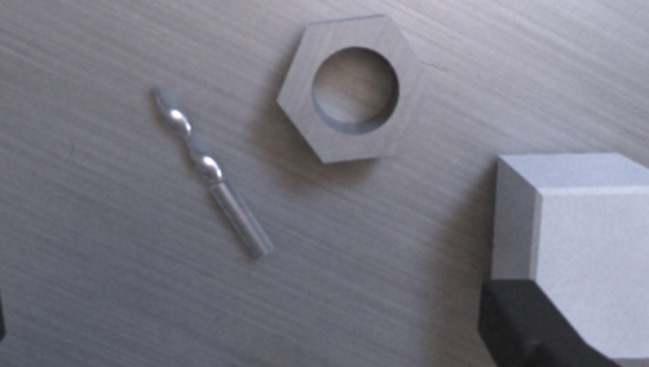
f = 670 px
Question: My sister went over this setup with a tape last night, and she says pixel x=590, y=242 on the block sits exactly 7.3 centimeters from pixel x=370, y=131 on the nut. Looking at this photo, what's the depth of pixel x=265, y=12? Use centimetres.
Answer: roughly 22.4 centimeters

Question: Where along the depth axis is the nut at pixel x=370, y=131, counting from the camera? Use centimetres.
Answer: roughly 21.3 centimeters

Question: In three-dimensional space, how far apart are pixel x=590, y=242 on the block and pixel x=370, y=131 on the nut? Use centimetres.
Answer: 7.3 centimeters

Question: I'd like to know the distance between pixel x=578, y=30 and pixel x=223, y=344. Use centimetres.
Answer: roughly 16.9 centimeters

